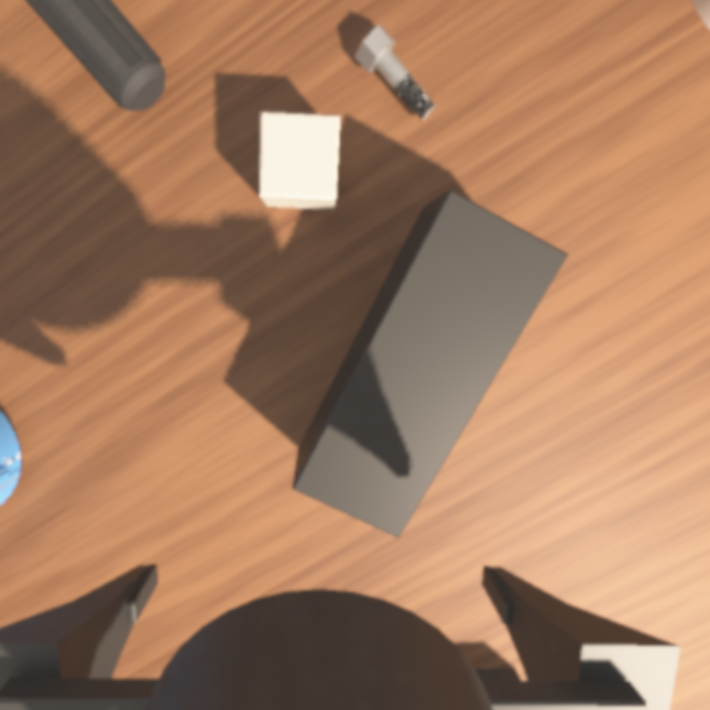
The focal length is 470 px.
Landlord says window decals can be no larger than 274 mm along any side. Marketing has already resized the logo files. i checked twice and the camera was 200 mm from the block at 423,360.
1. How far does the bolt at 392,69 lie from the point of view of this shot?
The camera is 219 mm from the bolt at 392,69.
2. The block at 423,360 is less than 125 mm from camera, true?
No.
